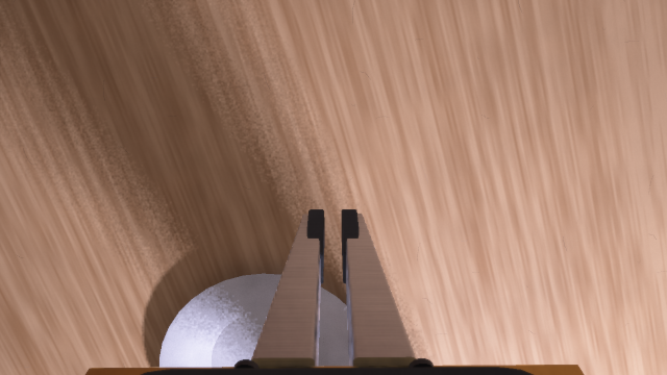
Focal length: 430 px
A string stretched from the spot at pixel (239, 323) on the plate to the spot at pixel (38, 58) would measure 221 millimeters.
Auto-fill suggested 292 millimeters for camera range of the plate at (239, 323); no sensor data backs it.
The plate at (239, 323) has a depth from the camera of 315 millimeters.
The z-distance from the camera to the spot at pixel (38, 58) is 275 millimeters.
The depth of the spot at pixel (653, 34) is 281 millimeters.
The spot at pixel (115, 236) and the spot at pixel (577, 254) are 332 millimeters apart.
